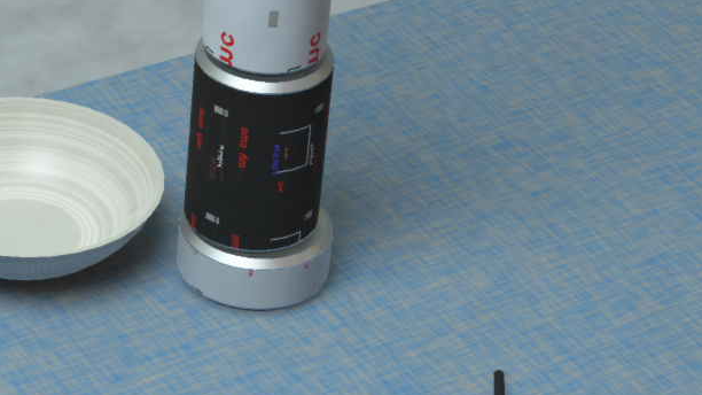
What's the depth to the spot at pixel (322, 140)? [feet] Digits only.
5.9
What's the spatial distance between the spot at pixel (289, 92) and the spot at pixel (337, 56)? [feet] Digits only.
1
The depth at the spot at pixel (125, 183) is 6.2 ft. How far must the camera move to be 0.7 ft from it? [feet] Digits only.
5.5
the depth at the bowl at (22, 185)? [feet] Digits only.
6.3
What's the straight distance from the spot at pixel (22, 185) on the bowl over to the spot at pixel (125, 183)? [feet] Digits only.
0.2
